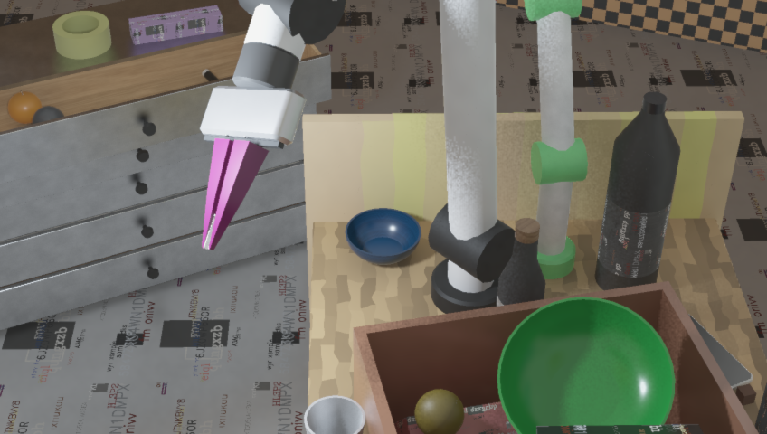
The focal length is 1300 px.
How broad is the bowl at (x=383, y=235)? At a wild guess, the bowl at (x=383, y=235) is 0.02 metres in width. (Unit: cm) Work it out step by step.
Depth ≈ 191.1 cm
Endpoints: (345, 236), (420, 236)
Size in the image = 420 - 345 = 75 px
Real size = depth · size in the image / focal length = 191.1 · 75 / 1300 = 11.0 cm
